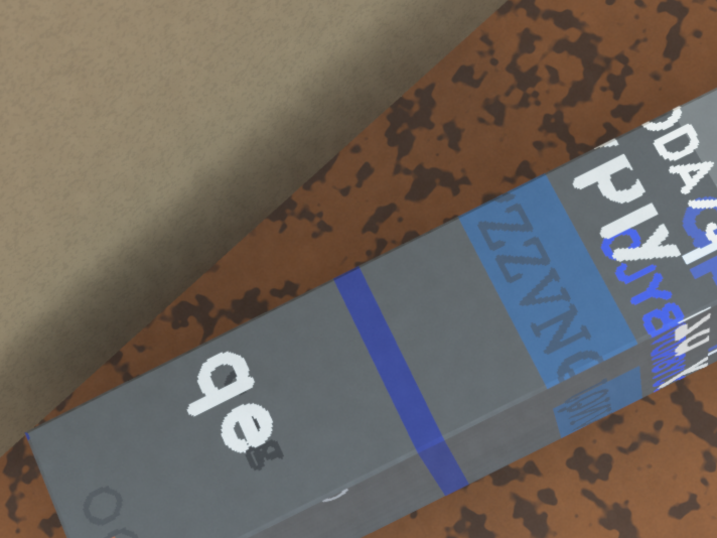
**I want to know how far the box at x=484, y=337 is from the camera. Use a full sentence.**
The camera is separated from the box at x=484, y=337 by 34.8 cm.

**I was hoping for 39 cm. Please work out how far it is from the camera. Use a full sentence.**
In camera coordinates, the box at x=484, y=337 has a depth of 34.8 cm.

